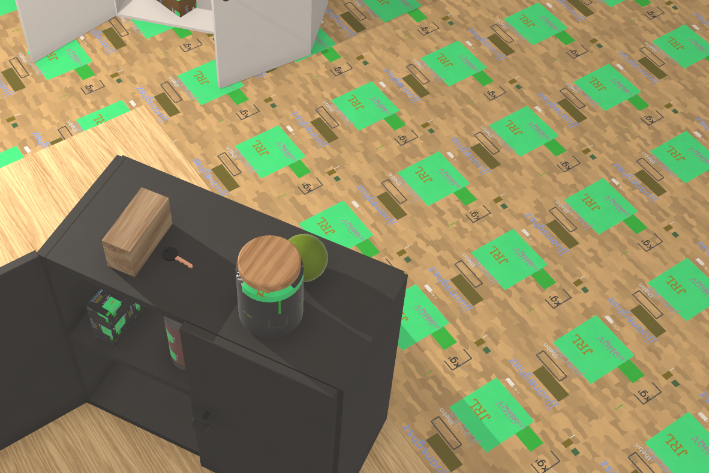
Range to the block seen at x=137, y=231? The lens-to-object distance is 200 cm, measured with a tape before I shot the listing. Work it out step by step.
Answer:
Depth ~ 200.0 cm, as given
There's nothing to calculate: the depth is 200.0 cm.
